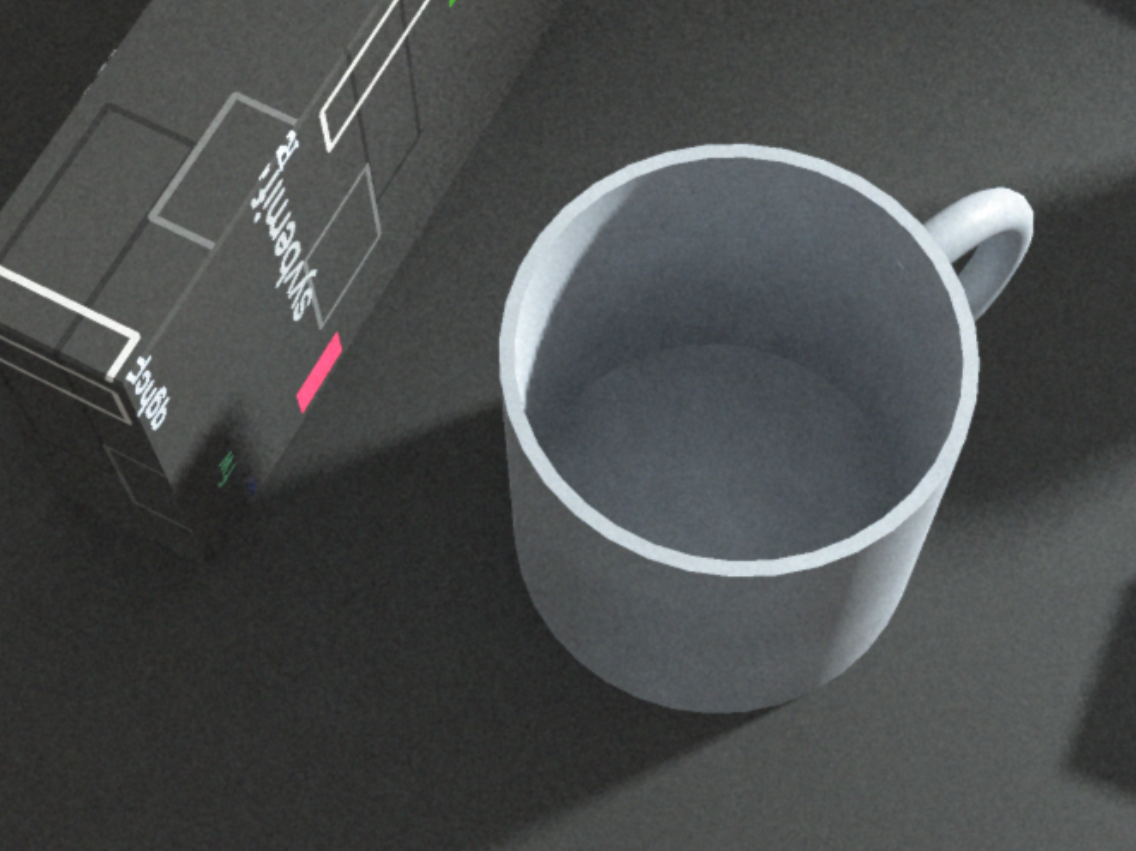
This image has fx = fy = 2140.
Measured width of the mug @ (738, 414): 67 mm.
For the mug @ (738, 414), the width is 67 mm.
